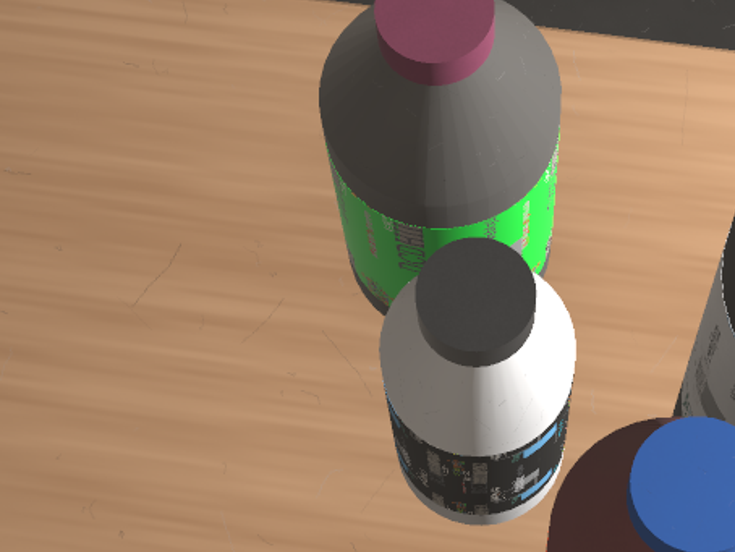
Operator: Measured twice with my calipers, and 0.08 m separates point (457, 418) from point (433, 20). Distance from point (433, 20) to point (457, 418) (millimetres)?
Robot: 80 millimeters
